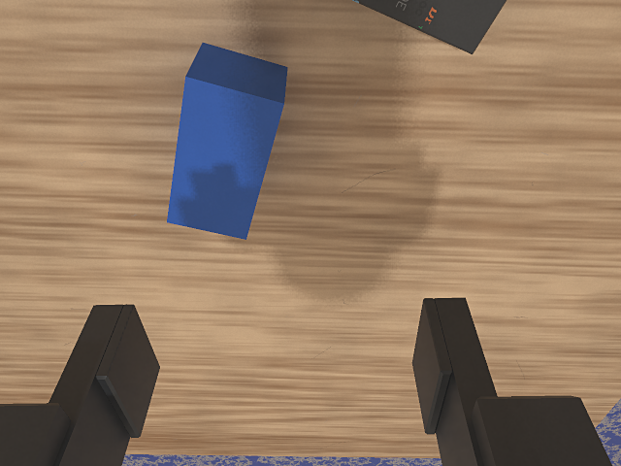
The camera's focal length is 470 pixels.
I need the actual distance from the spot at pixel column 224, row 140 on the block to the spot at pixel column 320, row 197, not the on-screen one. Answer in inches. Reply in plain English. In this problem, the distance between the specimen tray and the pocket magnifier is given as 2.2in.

Straight-line distance, the spot at pixel column 224, row 140 on the block to the spot at pixel column 320, row 197: 3.2in.

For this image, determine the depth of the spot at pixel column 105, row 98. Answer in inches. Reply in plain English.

The spot at pixel column 105, row 98 is at a depth of 8.9in.

